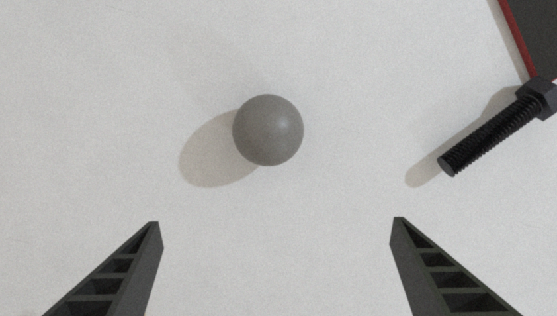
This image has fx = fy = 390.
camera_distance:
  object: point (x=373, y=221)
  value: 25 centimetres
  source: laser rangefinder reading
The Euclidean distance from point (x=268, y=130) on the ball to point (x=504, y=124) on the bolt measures 14.2 centimetres.
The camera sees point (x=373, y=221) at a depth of 25 centimetres.
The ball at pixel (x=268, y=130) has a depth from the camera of 19.1 centimetres.
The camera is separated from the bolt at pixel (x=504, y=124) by 22.7 centimetres.
